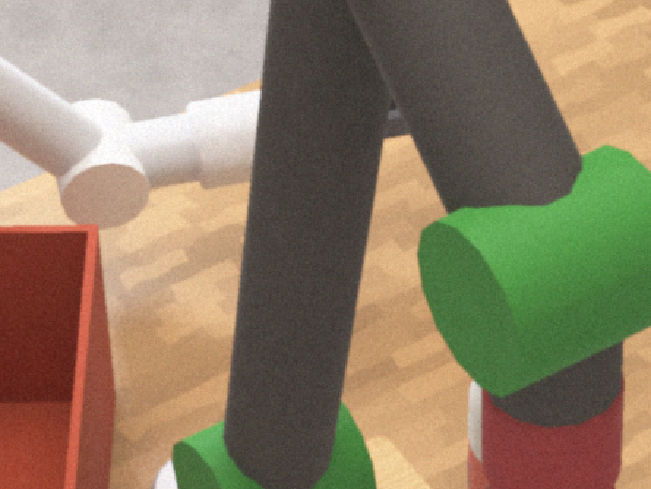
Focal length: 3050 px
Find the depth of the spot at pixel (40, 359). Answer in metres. 2.15
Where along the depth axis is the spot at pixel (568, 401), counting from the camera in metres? 1.43
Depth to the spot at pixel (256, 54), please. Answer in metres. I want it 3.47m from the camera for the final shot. 3.53
